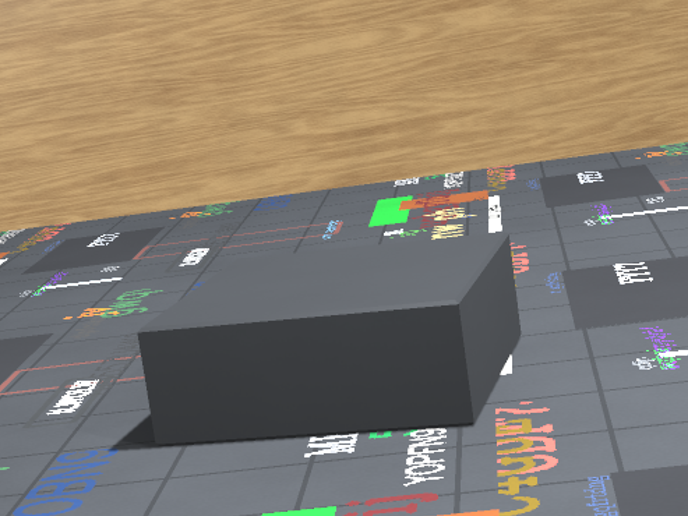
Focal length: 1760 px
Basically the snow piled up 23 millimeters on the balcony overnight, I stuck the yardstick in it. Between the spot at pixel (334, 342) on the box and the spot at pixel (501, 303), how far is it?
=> 57 millimeters
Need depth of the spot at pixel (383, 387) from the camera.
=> 349 millimeters
